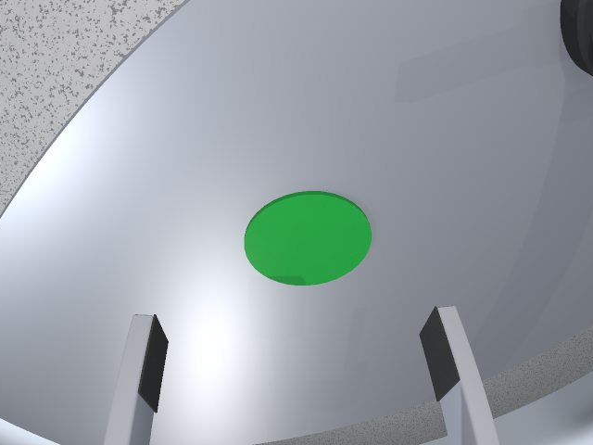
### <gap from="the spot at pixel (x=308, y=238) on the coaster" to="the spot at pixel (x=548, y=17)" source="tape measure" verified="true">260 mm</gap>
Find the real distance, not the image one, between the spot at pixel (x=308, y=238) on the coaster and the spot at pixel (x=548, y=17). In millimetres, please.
260

